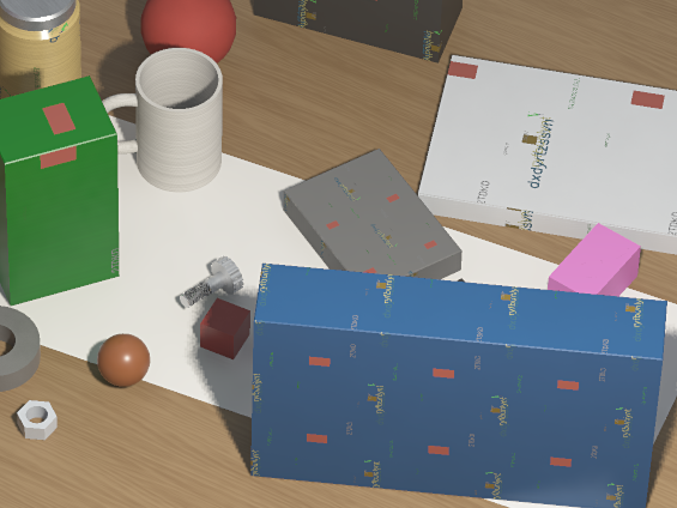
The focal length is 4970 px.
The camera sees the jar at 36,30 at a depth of 3.8 meters.
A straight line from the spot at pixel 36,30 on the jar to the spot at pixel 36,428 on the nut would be 0.33 meters long.
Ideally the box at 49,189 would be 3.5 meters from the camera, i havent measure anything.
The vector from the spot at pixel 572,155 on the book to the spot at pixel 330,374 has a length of 0.38 meters.
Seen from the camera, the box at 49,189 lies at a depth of 3.68 meters.
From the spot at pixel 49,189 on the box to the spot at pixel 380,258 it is 0.27 meters.
